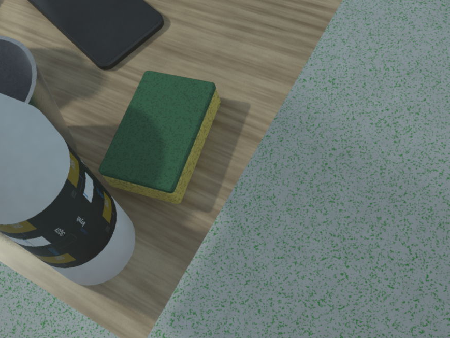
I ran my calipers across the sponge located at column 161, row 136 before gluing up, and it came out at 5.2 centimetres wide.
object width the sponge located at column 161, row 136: 5.2 centimetres
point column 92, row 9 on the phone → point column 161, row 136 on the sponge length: 14.1 centimetres
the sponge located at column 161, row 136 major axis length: 7.8 centimetres
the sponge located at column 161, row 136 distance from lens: 33.9 centimetres
